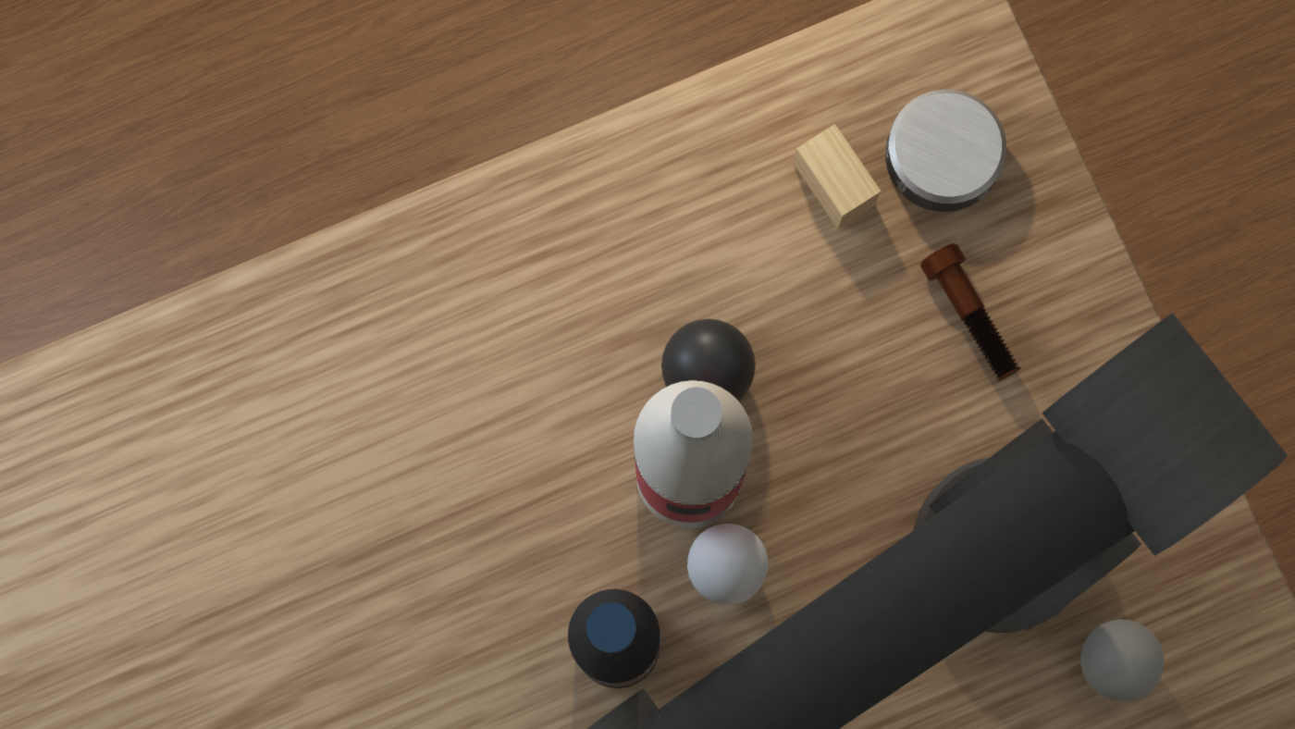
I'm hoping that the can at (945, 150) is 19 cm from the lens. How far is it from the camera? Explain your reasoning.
Real span: about 8.4 cm
Edge pixels: (893, 124), (997, 176)
Apparent span = sqrt((997 - 893)^2 + (176 - 124)^2) = 116 px
Focal length: about 2250 px
Distance from the camera = focal length * real span / apparent span = 2250 * 8.4 / 116 = 162.9 cm
